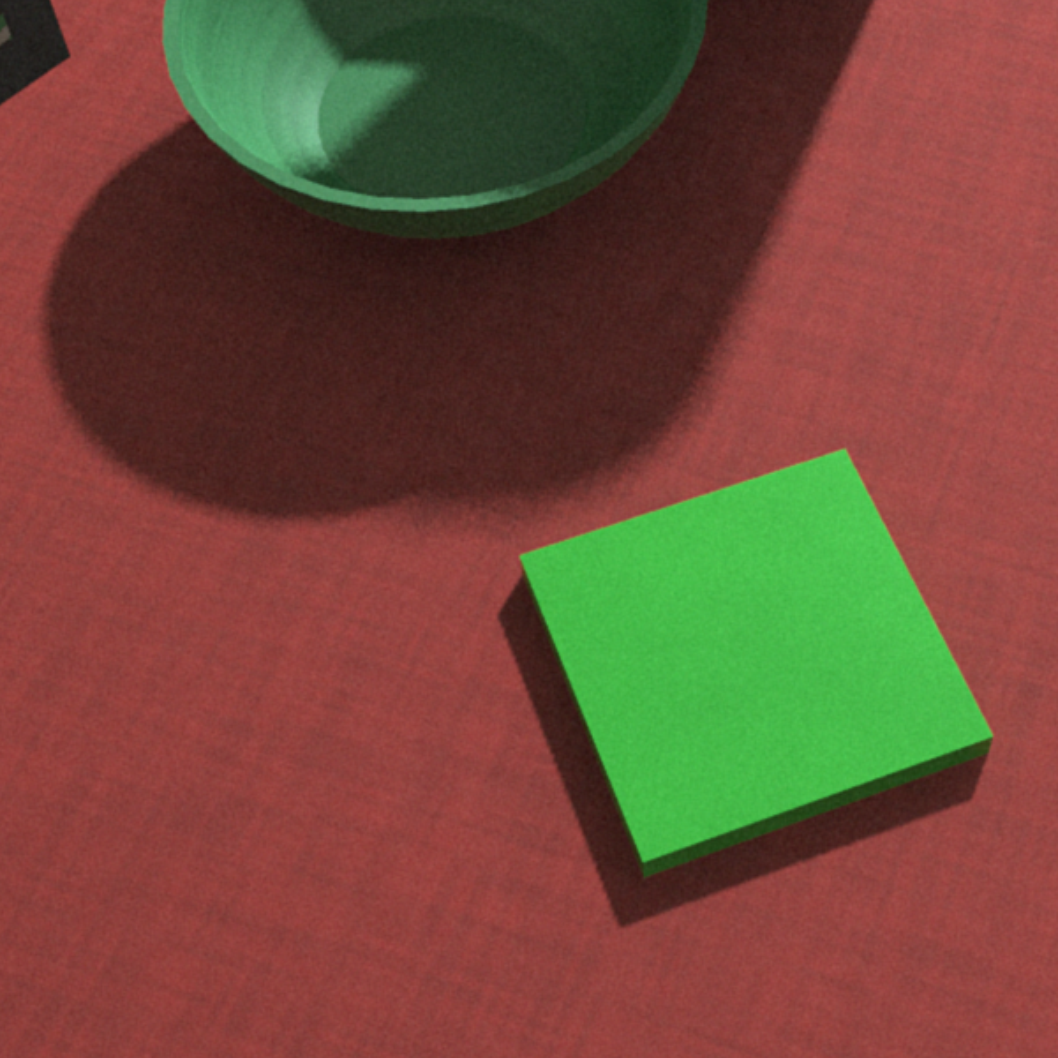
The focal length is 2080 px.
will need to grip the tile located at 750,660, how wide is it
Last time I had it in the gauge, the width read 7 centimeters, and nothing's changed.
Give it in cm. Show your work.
Actual span = 7.0 cm (your figure)
Answer: 7.0 cm
